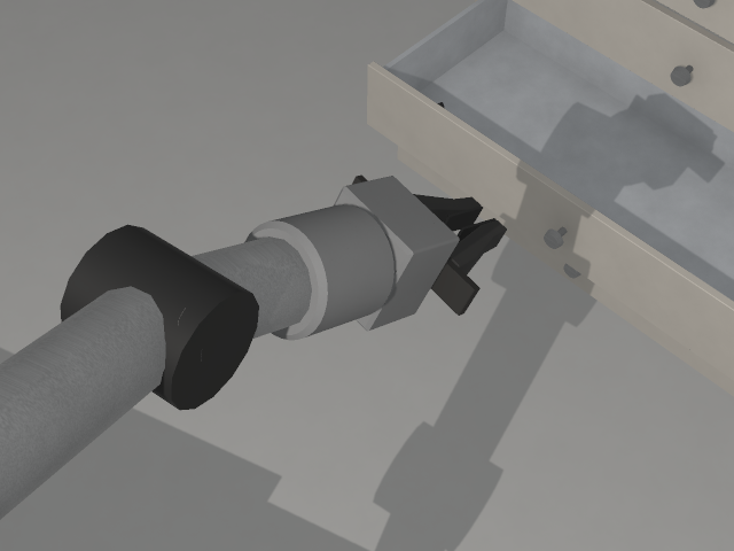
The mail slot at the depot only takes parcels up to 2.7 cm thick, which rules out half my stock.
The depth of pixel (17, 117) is 215 cm.
